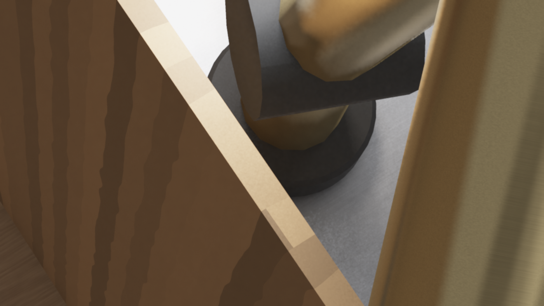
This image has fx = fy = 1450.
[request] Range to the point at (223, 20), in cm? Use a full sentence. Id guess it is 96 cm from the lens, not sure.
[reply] Seen from the camera, the point at (223, 20) lies at a depth of 116 cm.
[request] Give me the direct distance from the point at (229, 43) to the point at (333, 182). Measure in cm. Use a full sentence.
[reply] The distance from the point at (229, 43) to the point at (333, 182) is 16.2 cm.
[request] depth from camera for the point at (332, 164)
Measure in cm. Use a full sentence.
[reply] Measured from the camera, the point at (332, 164) is 109.8 cm away.
